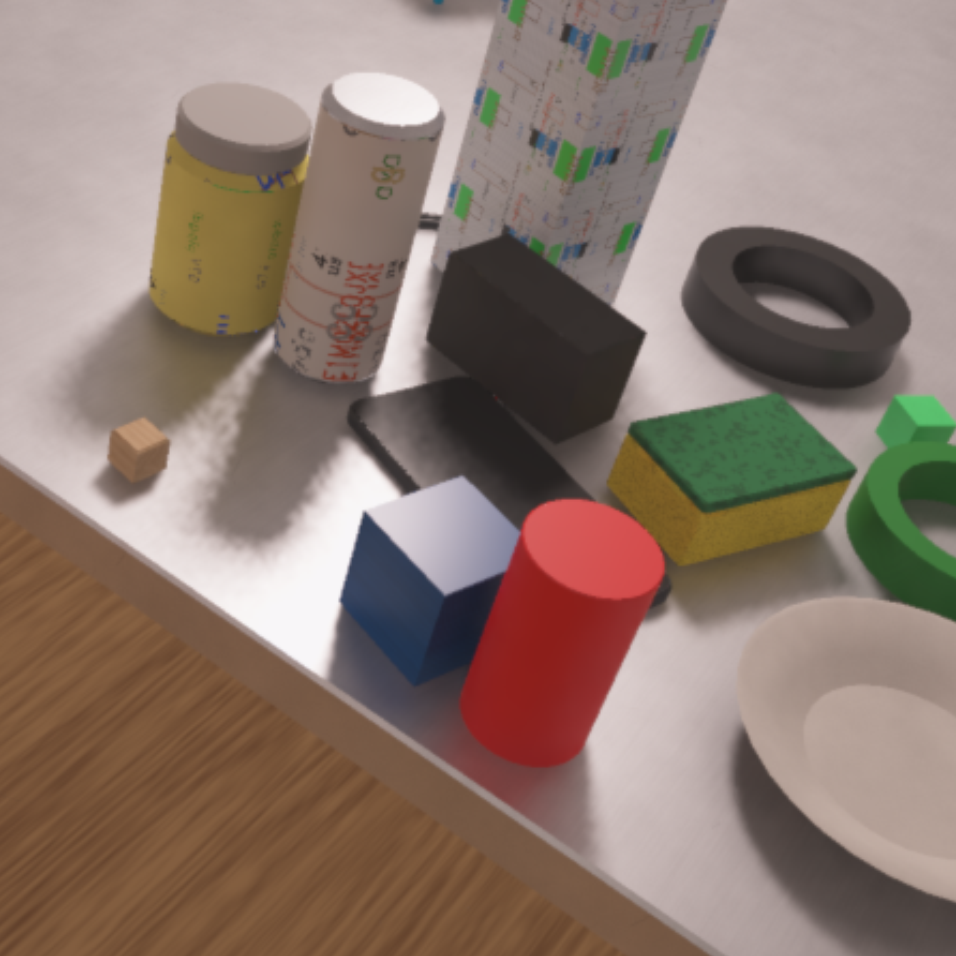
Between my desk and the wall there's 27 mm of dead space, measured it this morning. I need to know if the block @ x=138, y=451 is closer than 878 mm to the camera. Yep
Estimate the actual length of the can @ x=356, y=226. 140 mm
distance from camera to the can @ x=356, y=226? 635 mm
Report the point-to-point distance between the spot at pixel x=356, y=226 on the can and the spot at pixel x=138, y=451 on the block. 134 mm
